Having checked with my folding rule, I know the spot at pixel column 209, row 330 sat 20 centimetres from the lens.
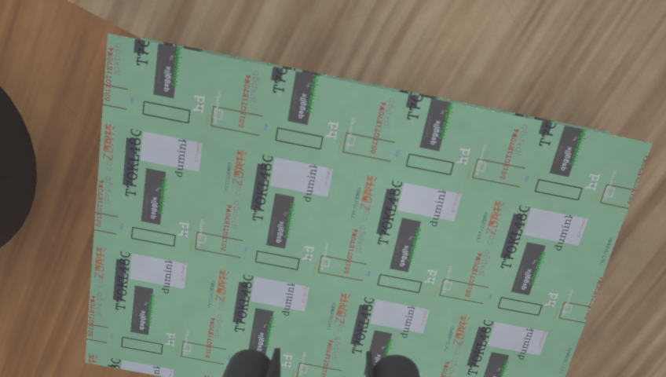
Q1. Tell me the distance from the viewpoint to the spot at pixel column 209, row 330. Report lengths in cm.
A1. 20cm.

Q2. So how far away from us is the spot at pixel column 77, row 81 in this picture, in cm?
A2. 20.4cm.

